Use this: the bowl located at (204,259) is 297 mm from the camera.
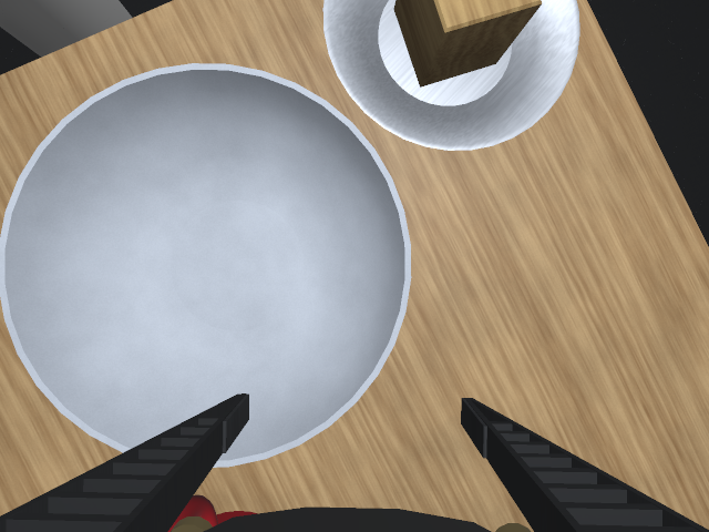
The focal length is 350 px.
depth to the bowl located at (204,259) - 297 mm.
